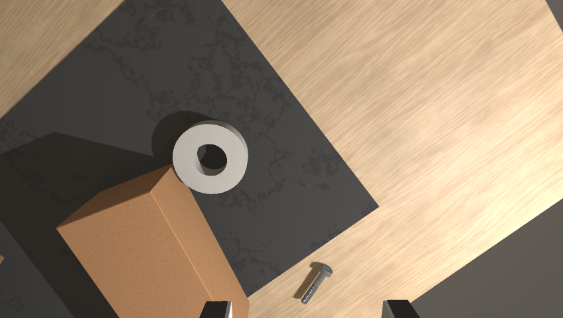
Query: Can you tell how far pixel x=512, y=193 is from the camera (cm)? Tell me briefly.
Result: Looks like 35.1 cm.
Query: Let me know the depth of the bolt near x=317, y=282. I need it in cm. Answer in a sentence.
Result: The depth is 36.2 cm.
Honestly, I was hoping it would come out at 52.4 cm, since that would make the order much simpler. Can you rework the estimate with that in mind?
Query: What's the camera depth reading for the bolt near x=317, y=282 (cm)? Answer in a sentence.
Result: The bolt near x=317, y=282 sits about 36.2 cm away.
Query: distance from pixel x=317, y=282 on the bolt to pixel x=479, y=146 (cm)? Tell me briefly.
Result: Roughly 22.7 cm.
